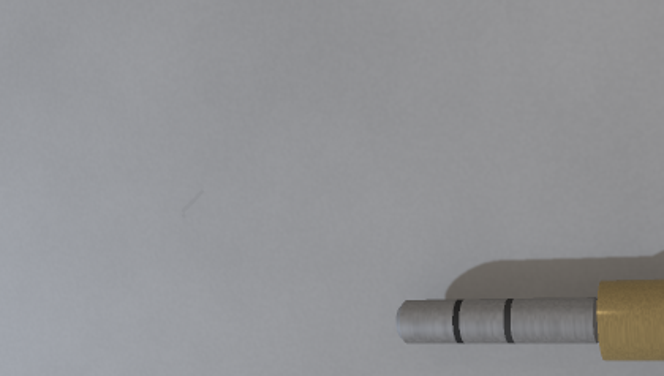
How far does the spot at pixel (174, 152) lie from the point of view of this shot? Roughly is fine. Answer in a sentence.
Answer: The z-distance from the camera to the spot at pixel (174, 152) is 0.15 m.
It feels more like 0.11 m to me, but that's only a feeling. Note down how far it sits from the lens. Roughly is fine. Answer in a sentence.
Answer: The spot at pixel (174, 152) has a depth from the camera of 0.15 m.
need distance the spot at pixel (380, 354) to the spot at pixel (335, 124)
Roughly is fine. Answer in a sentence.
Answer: Measured point to point, the spot at pixel (380, 354) and the spot at pixel (335, 124) are 0.04 m apart.
